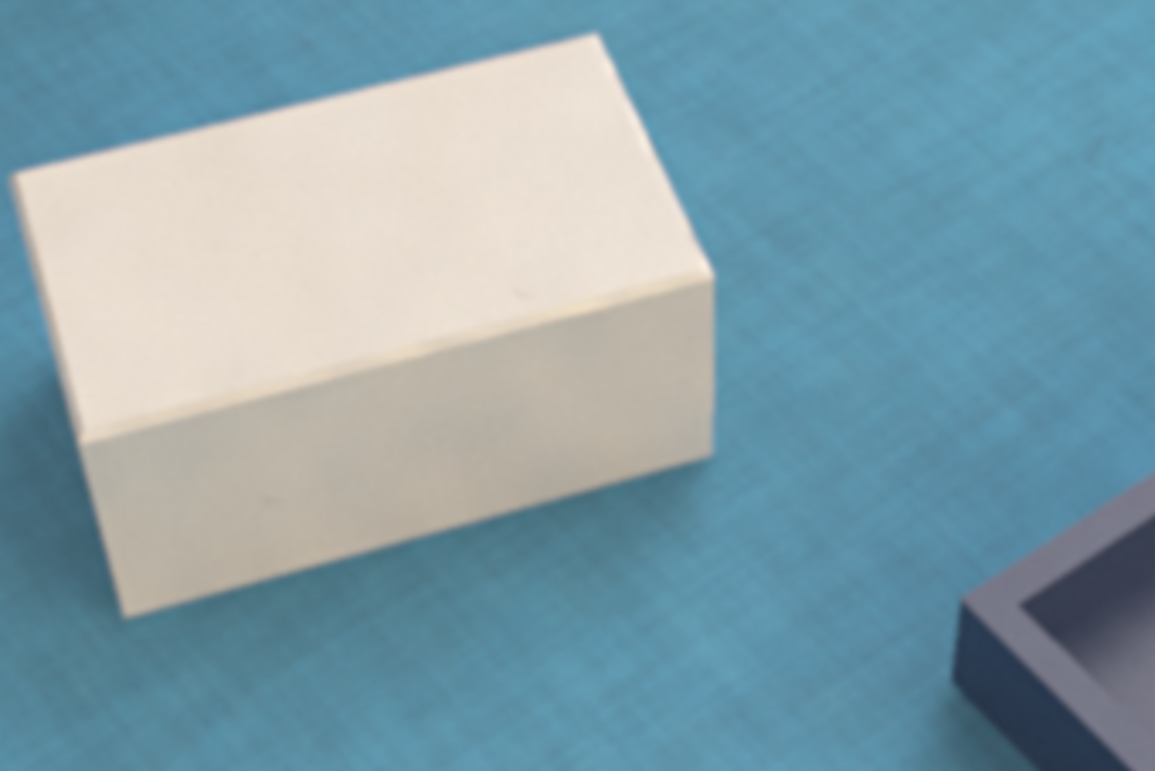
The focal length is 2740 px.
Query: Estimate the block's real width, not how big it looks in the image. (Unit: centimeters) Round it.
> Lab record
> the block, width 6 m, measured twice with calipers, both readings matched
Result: It looks closer to 6 centimeters, so I'd double-check that 6 m.
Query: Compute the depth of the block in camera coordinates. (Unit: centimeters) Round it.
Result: 26 centimeters
